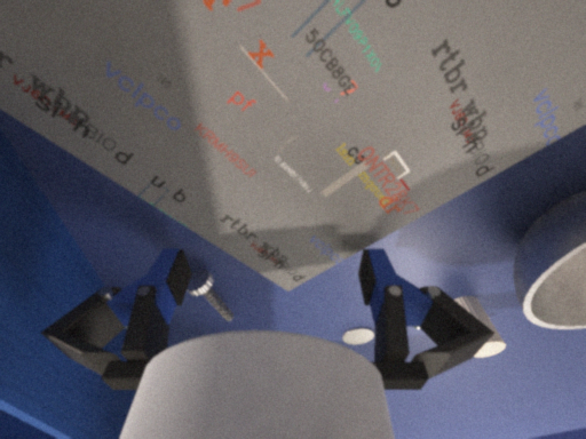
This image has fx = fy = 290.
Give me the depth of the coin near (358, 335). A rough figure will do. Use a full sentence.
The range from the camera to the coin near (358, 335) is 21 cm.
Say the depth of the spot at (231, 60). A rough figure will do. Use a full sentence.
The spot at (231, 60) sits 8 cm from the camera.
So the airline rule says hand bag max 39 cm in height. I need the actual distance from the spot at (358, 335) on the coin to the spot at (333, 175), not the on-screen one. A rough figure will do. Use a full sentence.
Going straight from the spot at (358, 335) on the coin to the spot at (333, 175) covers 15 cm.
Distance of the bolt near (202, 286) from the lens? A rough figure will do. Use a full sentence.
The range from the camera to the bolt near (202, 286) is 15 cm.
